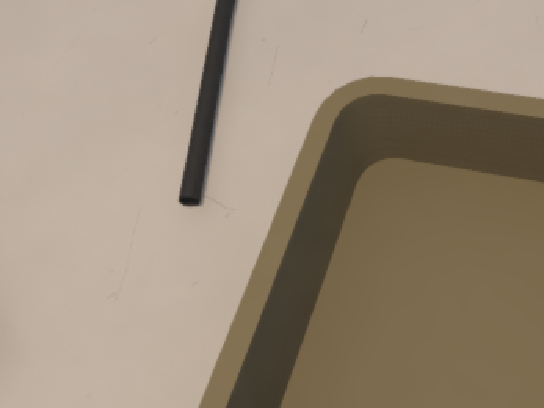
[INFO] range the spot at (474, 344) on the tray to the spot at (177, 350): 0.087 meters
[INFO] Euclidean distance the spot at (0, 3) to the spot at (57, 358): 0.162 meters
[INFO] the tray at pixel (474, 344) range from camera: 0.185 meters
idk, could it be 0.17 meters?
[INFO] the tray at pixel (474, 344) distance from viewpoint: 0.185 meters
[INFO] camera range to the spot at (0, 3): 0.313 meters
